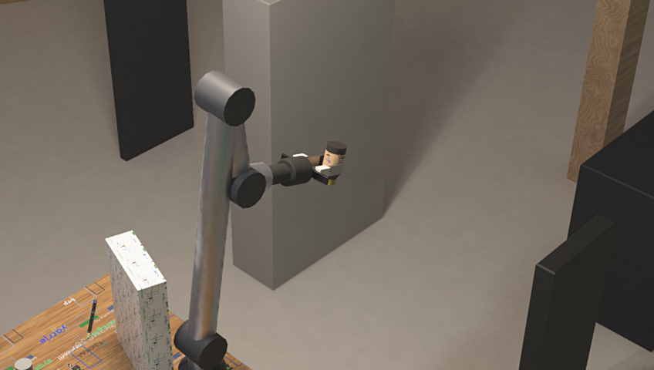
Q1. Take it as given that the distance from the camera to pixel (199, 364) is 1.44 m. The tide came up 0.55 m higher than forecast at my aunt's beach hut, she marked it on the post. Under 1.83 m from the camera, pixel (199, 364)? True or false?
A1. True.

